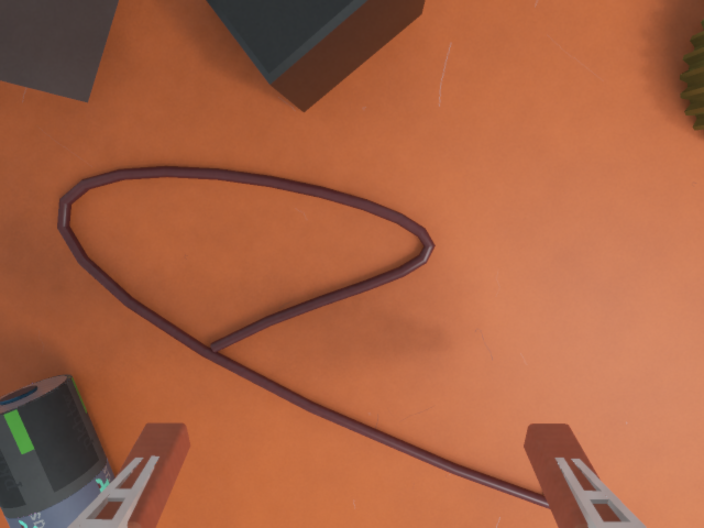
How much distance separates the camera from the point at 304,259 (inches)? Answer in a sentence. The distance between the lens and the point at 304,259 is 6.1 in.
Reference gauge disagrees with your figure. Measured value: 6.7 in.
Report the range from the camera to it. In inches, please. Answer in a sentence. The scene depth at the point at 304,259 is 6.7 in.
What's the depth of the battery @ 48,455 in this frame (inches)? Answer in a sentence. Measured from the camera, the battery @ 48,455 is 6.3 in away.
